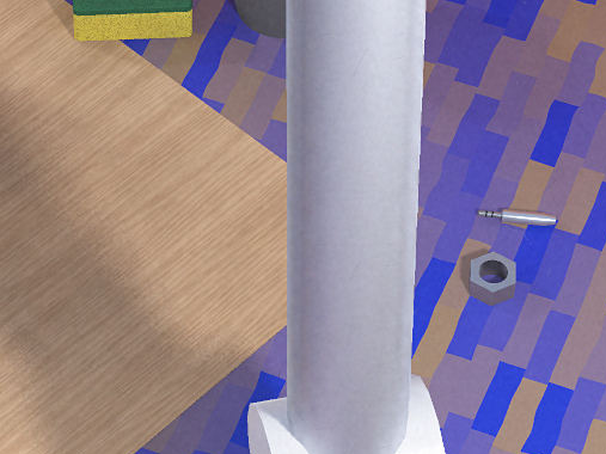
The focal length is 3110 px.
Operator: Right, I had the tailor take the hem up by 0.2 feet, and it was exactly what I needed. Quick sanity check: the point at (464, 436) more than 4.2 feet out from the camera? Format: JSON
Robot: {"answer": true}
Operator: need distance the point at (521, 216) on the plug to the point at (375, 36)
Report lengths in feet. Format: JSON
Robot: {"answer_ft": 1.7}
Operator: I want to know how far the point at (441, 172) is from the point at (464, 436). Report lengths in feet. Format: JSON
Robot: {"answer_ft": 0.6}
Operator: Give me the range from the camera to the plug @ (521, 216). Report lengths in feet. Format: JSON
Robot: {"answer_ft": 6}
